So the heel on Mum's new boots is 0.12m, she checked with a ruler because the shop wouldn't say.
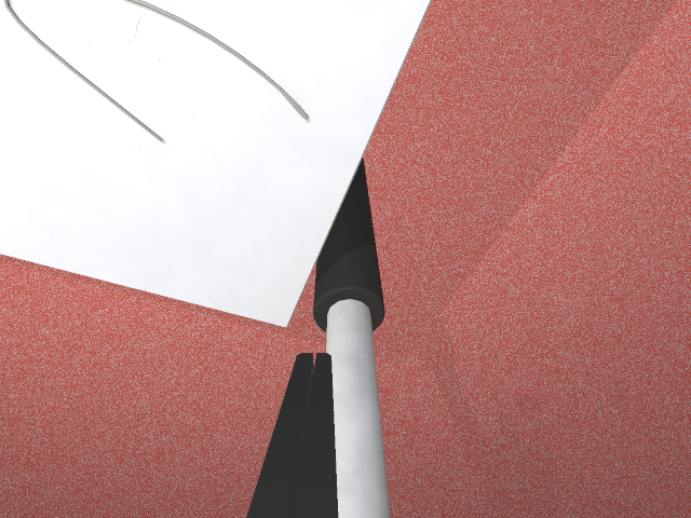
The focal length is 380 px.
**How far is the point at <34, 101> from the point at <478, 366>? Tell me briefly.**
The vector from the point at <34, 101> to the point at <478, 366> has a length of 2.059m.

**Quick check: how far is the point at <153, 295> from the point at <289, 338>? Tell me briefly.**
The straight-line distance between the point at <153, 295> and the point at <289, 338> is 0.639m.

